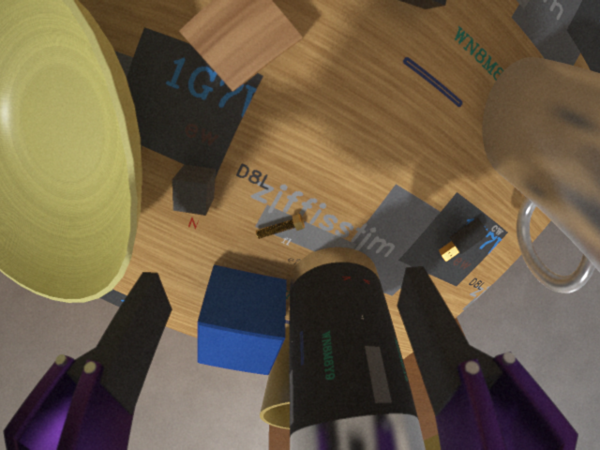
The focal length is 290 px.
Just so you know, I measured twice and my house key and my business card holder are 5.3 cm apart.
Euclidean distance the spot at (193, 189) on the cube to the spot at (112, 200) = 6 cm
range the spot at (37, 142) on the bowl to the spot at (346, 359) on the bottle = 23 cm
